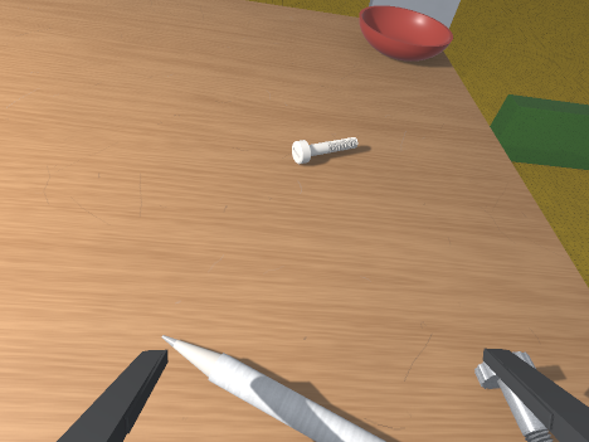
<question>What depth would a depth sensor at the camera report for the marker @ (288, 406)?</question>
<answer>0.158 m</answer>
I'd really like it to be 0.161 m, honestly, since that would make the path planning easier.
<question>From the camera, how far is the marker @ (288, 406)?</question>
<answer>0.158 m</answer>
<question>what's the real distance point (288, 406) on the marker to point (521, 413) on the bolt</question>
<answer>0.095 m</answer>
